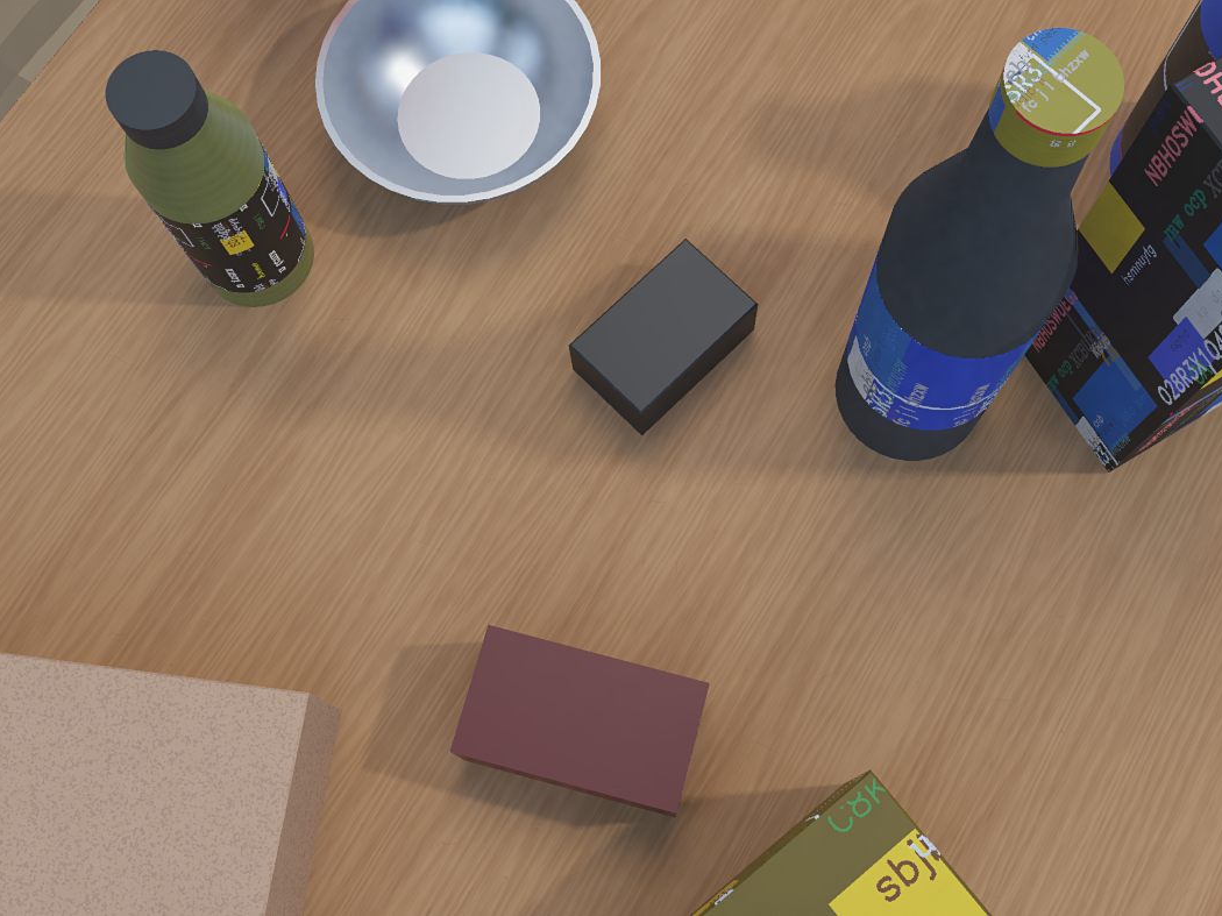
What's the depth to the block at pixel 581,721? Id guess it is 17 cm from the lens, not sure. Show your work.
True size ≈ 4.8 cm
Edges: (562, 786), (597, 653)
Size in pixels = √((597 - 562)² + (786 - 653)²) = 138 px
Focal length ≈ 1400 px
Distance from the camera = focal length × true size / size in pixels = 1400 × 4.8 / 138 = 48.7 cm
